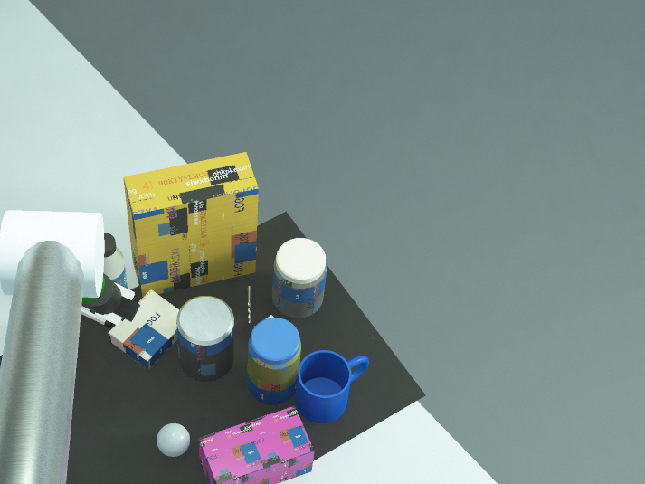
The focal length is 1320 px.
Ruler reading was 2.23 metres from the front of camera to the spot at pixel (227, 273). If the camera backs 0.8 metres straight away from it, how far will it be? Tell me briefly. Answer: It works out to 3.03 metres.
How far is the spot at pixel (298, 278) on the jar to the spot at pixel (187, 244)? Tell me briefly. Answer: Straight line: 0.19 metres.
